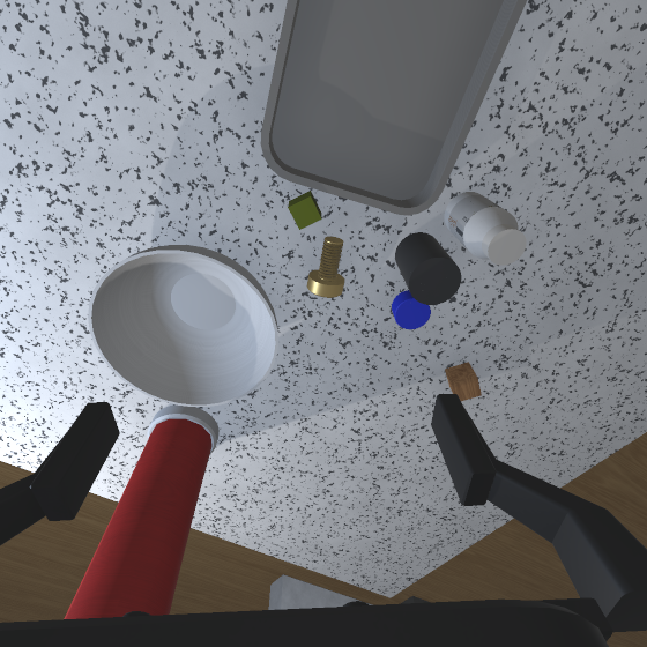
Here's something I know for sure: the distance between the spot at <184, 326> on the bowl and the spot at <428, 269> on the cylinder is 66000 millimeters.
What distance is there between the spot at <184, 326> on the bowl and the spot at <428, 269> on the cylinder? About 274 millimeters, going by the photo. Is 66000 millimeters a typo?
